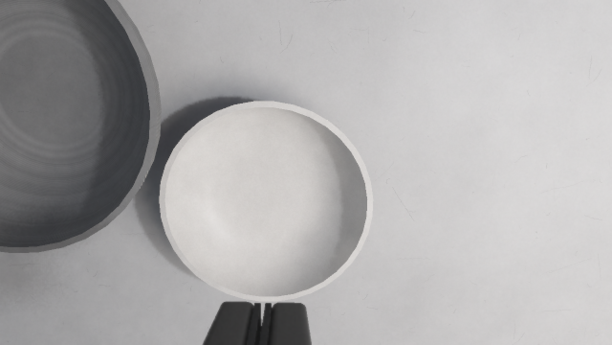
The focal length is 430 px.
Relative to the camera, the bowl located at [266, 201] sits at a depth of 24.6 cm.
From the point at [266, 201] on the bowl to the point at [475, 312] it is 15.3 cm.
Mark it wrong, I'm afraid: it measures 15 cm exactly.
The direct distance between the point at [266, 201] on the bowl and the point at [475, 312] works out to 15 cm.
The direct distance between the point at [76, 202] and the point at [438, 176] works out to 19.5 cm.
